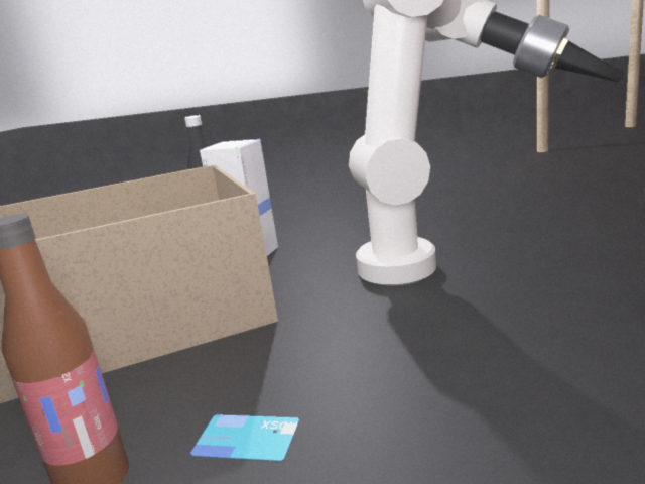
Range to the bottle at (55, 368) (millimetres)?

roughly 392 millimeters

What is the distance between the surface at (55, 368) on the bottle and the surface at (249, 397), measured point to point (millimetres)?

roughly 199 millimeters

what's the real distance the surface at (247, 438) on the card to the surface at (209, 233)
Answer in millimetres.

roughly 245 millimeters

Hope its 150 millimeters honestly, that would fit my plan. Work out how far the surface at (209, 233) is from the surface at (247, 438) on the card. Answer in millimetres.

roughly 245 millimeters

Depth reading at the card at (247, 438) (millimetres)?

roughly 476 millimeters

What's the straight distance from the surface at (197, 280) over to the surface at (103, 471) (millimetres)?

roughly 247 millimeters

